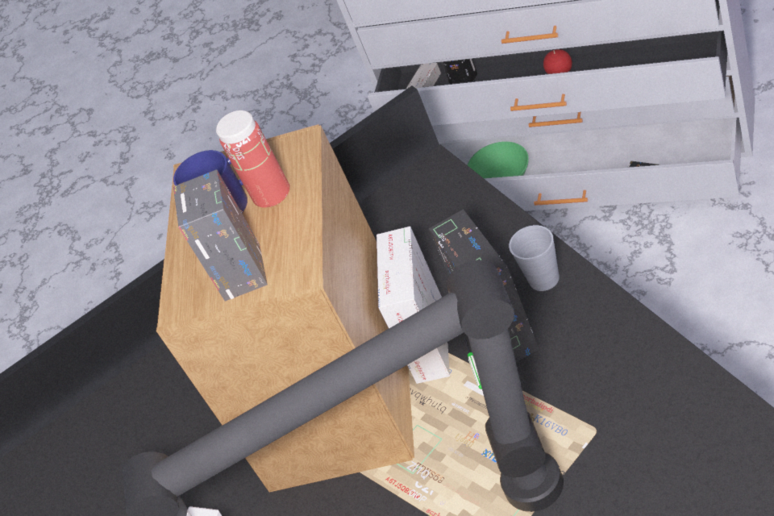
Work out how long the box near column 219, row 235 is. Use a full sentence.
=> Along its longest axis, the box near column 219, row 235 measures 0.18 meters.
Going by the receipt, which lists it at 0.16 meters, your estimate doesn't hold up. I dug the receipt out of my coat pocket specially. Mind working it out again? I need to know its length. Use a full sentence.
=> The longest visible dimension of the box near column 219, row 235 is 0.16 meters.
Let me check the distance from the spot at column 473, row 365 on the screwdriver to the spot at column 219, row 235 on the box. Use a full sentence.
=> The direct distance between the spot at column 473, row 365 on the screwdriver and the spot at column 219, row 235 on the box works out to 0.53 meters.
